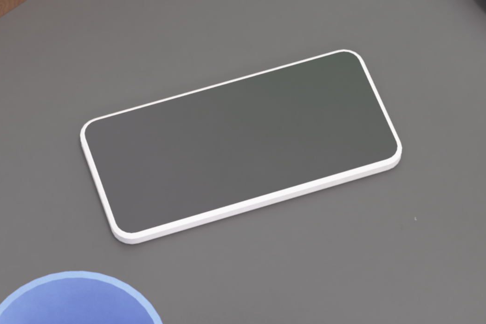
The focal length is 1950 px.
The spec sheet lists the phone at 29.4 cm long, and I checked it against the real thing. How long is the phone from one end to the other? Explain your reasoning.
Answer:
True size = 29.4 cm (given)
Answer: 29.4 cm
